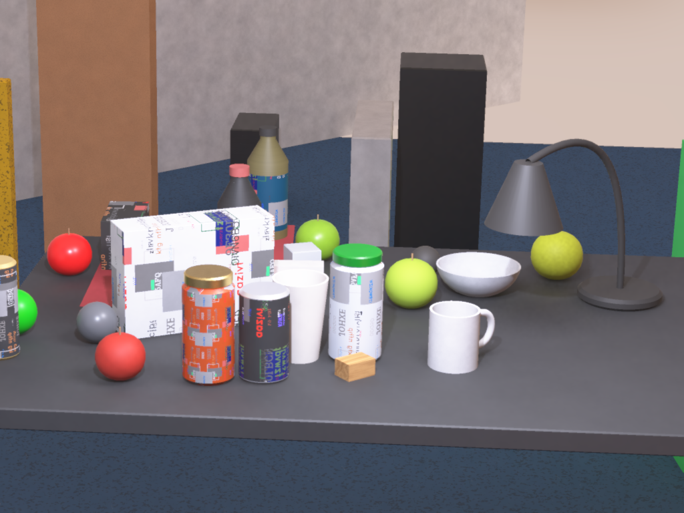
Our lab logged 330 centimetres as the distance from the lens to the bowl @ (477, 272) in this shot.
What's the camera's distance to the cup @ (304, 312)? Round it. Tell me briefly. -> The camera is 280 centimetres from the cup @ (304, 312).
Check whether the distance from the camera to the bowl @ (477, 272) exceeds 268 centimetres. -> Yes
